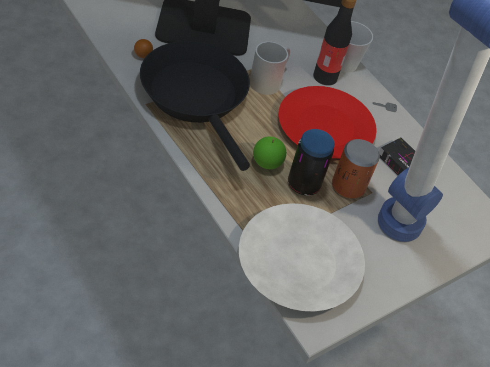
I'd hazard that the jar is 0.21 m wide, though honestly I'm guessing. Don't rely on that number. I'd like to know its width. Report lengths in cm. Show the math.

Distance ≈ 140.8 cm
Opposite edges: (294, 156), (327, 167)
Span in pixels = √((327 - 294)² + (167 - 156)²) = 35 px
Focal length ≈ 720 px
True span = distance × span in pixels / focal length = 140.8 × 35 / 720 = 6.8 cm
